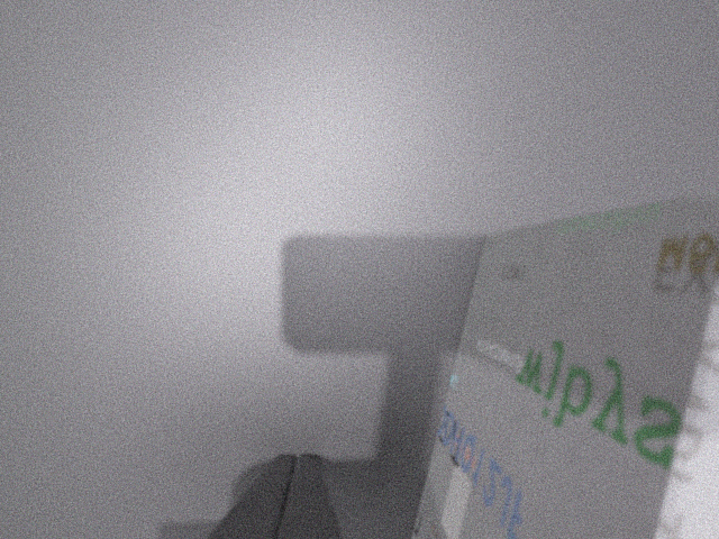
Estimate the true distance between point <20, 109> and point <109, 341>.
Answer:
68mm
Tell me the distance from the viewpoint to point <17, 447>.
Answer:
126mm
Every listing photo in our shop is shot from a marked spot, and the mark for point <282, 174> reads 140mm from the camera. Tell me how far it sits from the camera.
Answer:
140mm
